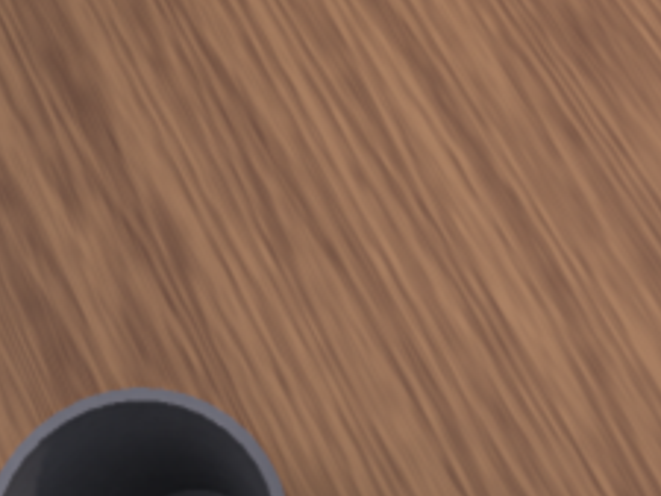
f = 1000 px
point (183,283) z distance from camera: 331 mm.
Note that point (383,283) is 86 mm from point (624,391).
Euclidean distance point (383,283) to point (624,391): 86 mm.
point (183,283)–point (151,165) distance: 46 mm.
